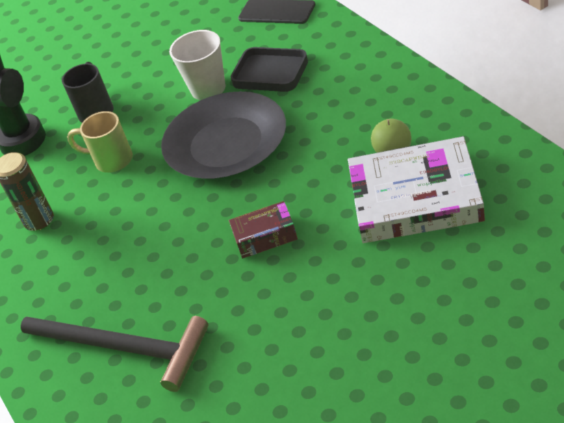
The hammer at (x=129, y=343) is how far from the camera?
1.4 metres
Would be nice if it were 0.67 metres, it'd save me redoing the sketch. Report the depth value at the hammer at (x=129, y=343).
1.4 metres
